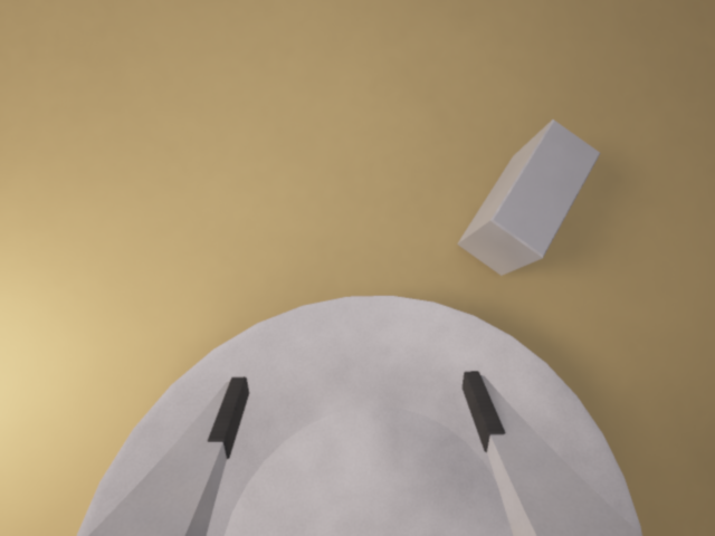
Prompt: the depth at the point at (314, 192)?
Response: 214 millimeters

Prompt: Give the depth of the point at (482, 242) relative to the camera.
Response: 204 millimeters

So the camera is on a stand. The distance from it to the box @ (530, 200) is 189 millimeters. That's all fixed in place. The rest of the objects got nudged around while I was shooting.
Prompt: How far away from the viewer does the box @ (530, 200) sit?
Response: 189 millimeters

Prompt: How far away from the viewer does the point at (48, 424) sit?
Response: 170 millimeters

